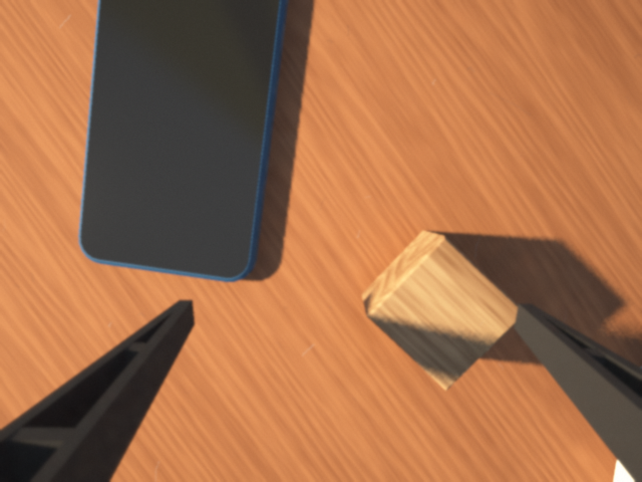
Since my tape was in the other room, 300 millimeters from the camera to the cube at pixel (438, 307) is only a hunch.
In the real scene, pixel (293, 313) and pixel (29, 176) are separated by 126 millimeters, point to point.
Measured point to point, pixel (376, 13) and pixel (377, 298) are 111 millimeters apart.
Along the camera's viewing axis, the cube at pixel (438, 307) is 129 millimeters out.
